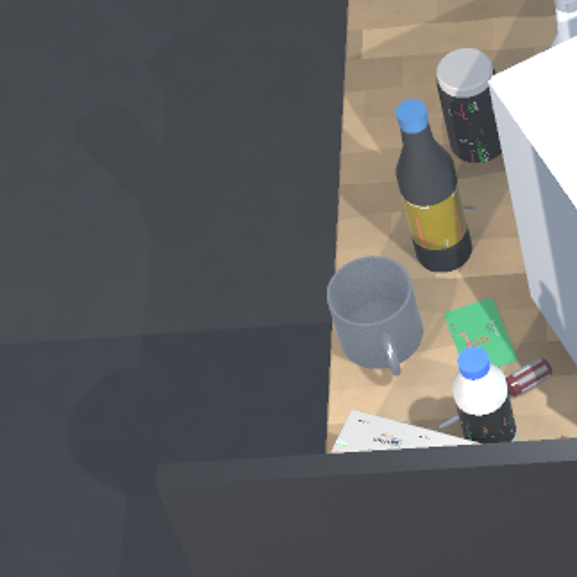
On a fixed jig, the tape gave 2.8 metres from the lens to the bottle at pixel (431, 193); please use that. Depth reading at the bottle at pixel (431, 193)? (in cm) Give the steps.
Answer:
Distance = 280.0 cm (as stated)
No estimate is needed, so the answer is 280.0 cm.
